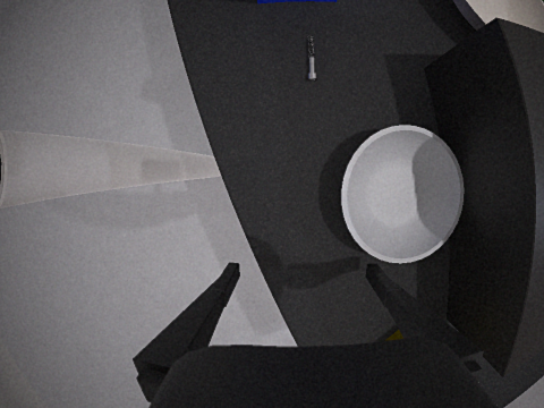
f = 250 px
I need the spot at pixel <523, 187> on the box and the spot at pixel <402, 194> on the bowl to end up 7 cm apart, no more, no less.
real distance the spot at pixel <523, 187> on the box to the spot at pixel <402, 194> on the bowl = 8 cm
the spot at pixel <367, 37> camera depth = 14 cm
